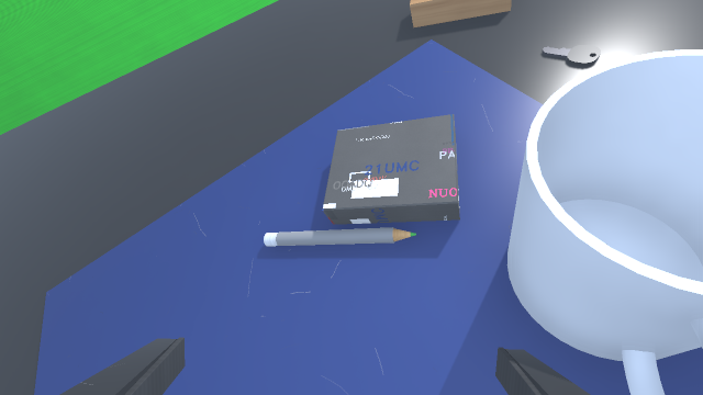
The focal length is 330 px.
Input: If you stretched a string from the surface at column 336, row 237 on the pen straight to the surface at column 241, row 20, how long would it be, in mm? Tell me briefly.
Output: Approximately 400 mm.
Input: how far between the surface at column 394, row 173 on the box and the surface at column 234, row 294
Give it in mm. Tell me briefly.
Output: roughly 136 mm
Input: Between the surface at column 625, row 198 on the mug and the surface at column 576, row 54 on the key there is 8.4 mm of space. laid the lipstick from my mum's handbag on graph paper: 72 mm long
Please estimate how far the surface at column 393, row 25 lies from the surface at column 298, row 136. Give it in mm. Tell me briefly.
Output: Somewhere around 159 mm.
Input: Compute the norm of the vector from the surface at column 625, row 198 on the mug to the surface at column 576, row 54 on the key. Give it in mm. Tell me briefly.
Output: About 128 mm, going by the photo. Is 8.4 mm a typo?
